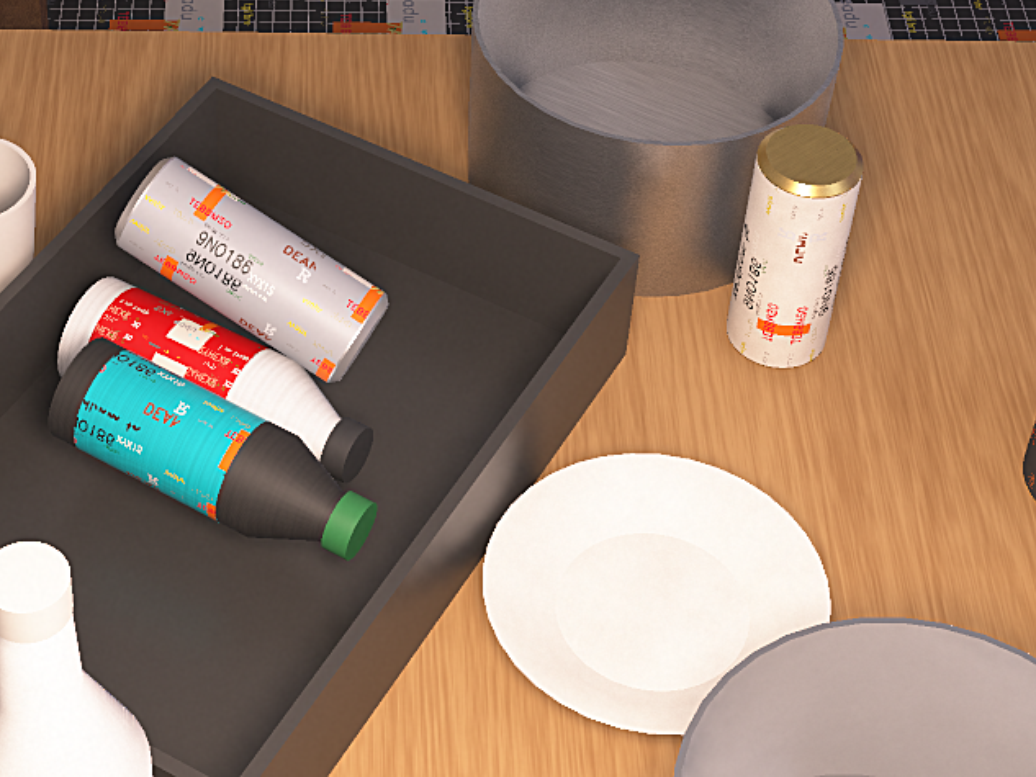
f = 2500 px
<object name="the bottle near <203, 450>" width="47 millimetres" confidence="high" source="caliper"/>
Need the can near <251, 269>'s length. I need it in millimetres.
119 millimetres
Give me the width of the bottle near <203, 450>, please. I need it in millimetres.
47 millimetres
